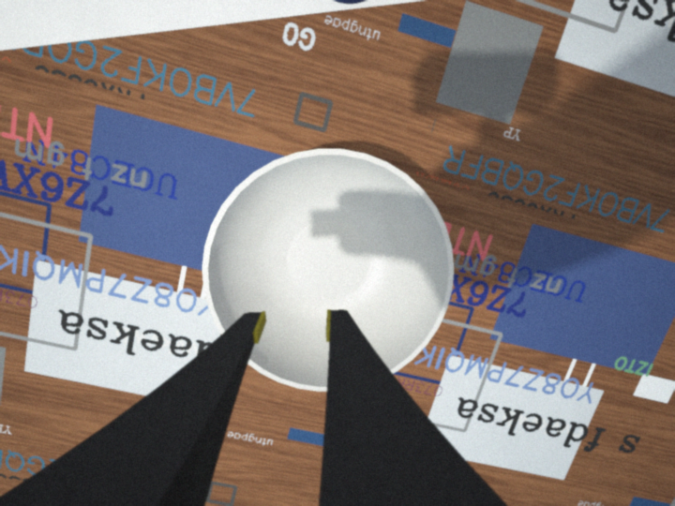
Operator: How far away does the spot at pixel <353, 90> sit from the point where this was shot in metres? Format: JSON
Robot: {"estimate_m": 0.242}
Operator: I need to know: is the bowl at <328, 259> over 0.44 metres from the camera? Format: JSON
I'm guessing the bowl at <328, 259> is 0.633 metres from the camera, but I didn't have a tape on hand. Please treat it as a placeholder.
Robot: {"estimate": false}
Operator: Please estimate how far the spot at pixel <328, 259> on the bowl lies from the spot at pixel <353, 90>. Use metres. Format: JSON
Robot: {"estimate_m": 0.114}
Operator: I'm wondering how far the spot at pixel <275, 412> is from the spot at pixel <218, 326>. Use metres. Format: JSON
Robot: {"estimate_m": 0.109}
